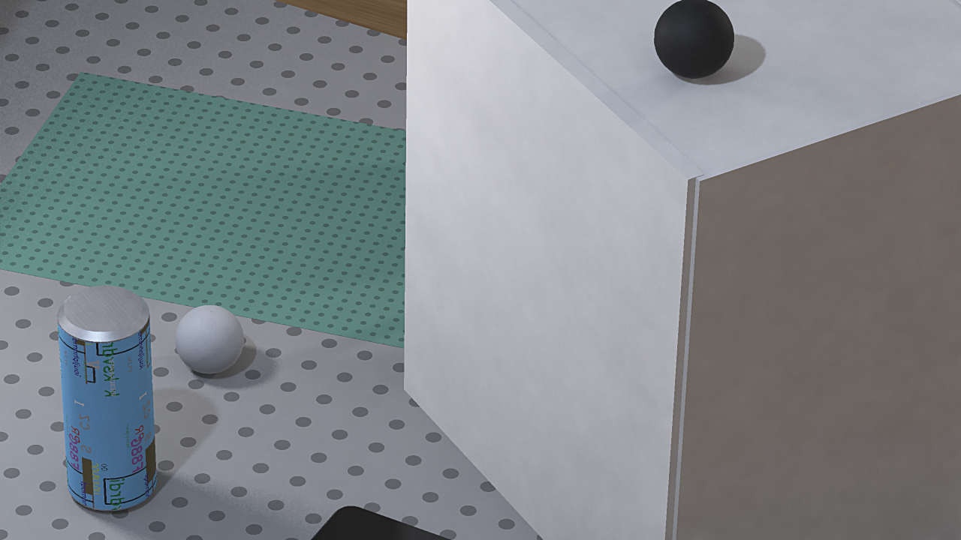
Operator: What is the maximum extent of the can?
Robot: around 0.14 meters
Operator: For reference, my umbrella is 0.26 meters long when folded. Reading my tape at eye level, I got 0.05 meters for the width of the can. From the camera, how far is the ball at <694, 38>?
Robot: around 1.82 meters
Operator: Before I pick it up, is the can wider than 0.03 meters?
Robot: yes
